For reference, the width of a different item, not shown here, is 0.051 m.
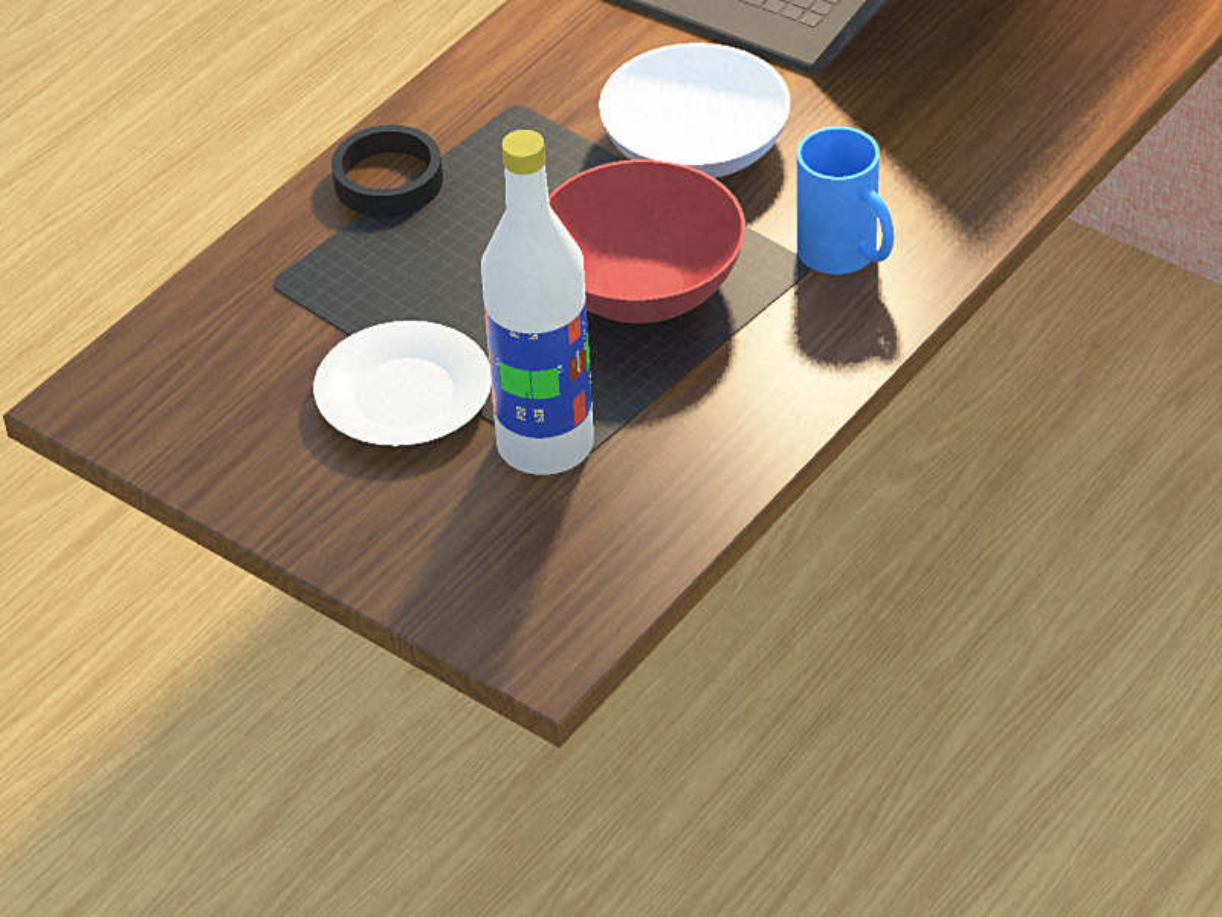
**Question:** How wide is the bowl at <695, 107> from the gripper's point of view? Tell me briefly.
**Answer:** Edge to edge, the bowl at <695, 107> spans 0.16 m.

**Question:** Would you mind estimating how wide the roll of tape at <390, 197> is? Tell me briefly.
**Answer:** The roll of tape at <390, 197> has a width of 0.09 m.

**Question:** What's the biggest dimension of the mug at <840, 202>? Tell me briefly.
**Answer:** The true length of the mug at <840, 202>, not its pixel size, is 0.12 m.

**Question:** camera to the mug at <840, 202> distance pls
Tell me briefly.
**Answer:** The z-distance from the camera to the mug at <840, 202> is 2.55 m.

